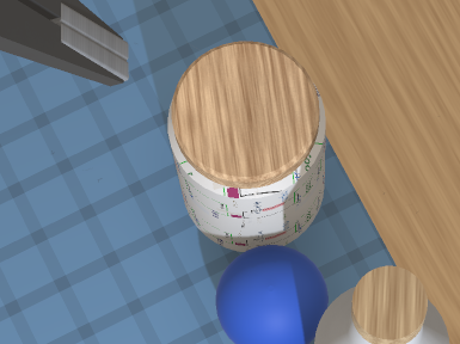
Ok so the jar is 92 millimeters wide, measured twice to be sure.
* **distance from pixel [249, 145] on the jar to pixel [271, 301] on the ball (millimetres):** 121
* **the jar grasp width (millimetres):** 92
